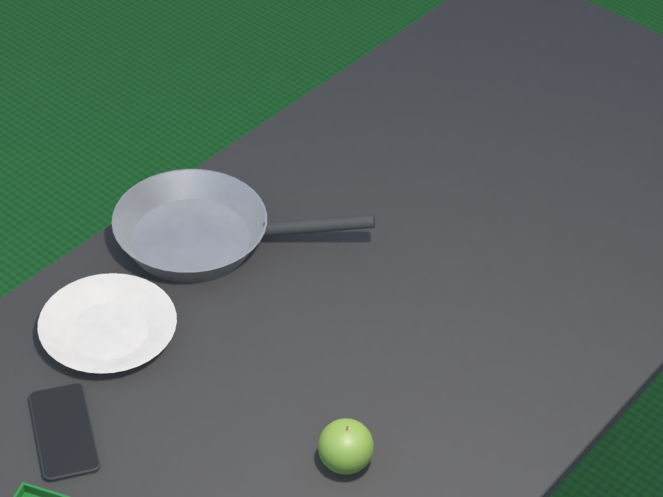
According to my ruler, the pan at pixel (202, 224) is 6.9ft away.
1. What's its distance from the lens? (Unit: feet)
6.9
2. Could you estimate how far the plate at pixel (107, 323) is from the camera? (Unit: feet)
6.4
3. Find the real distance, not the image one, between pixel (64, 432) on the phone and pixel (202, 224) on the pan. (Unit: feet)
1.5
